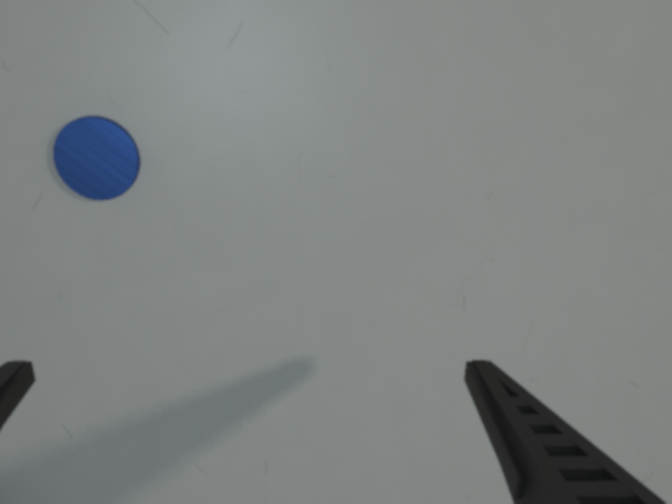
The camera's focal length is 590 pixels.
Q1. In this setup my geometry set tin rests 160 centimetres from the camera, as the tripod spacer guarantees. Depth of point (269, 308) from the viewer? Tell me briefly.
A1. Estimated at 14.8 centimetres.

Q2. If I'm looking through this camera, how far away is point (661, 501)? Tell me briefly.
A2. It's about 8.1 centimetres away.

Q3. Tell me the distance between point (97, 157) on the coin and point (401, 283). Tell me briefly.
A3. Approximately 7.7 centimetres.

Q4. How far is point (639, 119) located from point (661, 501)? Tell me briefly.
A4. Approximately 8.6 centimetres.

